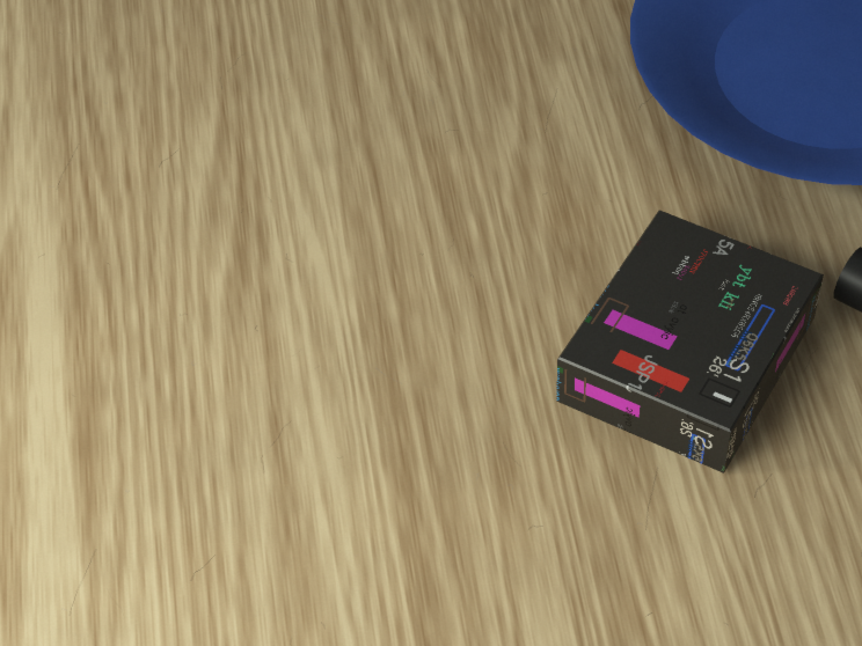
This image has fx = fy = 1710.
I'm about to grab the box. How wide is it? Maybe 3.2 inches.
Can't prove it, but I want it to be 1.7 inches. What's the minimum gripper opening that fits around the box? Just about 3.2 inches.
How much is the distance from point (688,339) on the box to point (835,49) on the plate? Looks like 8.6 inches.
